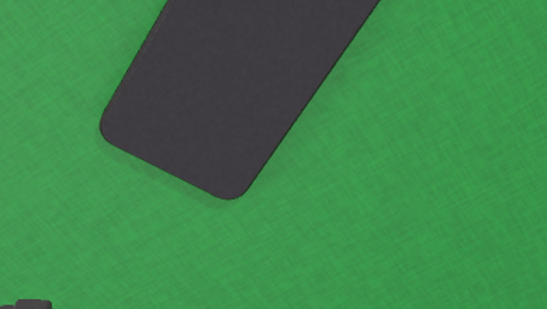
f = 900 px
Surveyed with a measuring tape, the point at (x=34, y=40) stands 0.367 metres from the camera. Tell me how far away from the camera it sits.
0.367 metres
